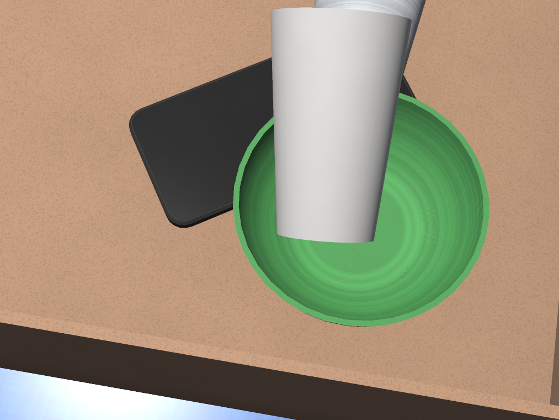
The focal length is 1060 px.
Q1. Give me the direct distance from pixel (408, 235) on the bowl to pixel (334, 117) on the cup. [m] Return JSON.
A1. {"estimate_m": 0.111}

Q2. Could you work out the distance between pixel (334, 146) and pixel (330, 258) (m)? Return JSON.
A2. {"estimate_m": 0.096}

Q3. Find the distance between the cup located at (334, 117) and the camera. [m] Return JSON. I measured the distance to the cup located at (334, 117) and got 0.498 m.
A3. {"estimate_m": 0.498}

